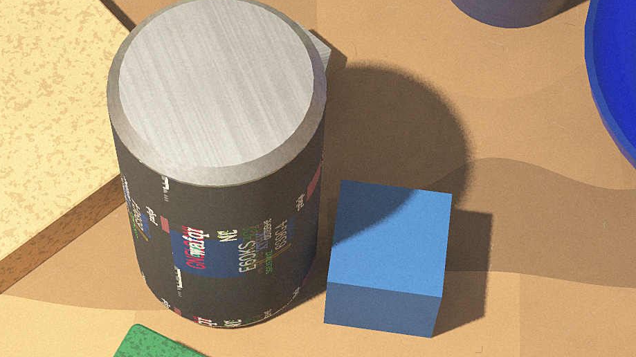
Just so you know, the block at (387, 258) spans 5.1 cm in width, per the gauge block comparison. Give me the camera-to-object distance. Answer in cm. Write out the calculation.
Actual span ≈ 5.1 cm, as given
Opposite edges: (331, 251), (444, 266)
Span in the image = √((444 − 331)² + (266 − 251)²) = 114 px
Focal length ≈ 1490 px
Distance from the camera = focal length × actual span / span in the image = 1490 × 5.1 / 114 = 66.7 cm
